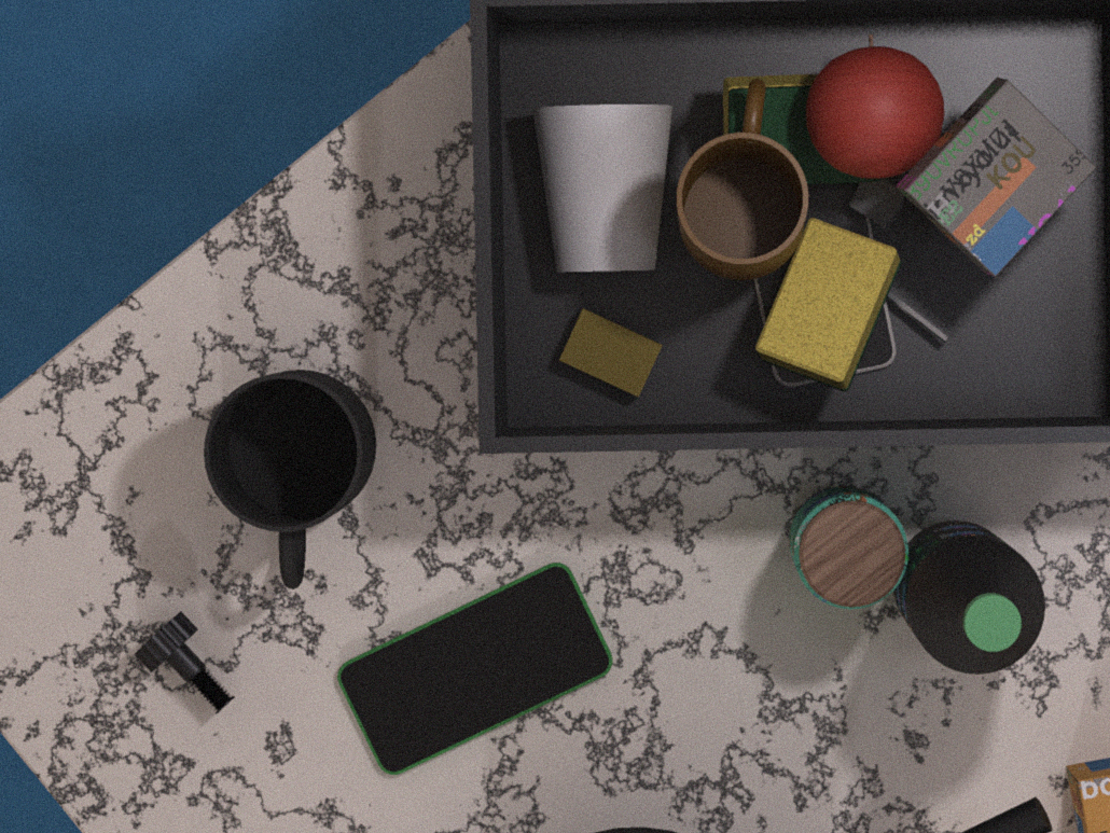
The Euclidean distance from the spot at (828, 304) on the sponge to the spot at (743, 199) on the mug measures 0.08m.
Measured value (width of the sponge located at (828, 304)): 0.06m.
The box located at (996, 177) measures 0.09m across.
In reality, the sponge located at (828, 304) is 0.06m wide.
